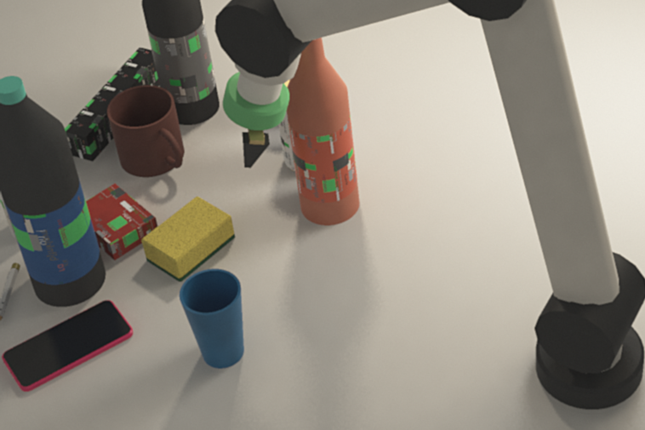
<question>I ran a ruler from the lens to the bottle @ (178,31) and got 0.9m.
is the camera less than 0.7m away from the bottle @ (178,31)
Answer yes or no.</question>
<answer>No.</answer>
